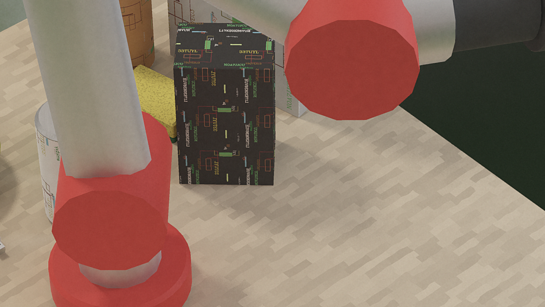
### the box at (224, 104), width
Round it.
9 cm

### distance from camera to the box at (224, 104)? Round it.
181 cm

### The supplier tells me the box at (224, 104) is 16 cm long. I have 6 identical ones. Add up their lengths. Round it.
96 cm

